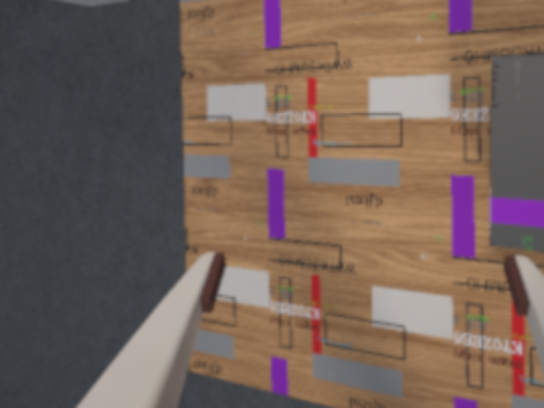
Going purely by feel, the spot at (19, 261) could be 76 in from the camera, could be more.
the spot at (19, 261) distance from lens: 94 in
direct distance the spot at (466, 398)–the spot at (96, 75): 72 in
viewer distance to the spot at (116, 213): 80 in
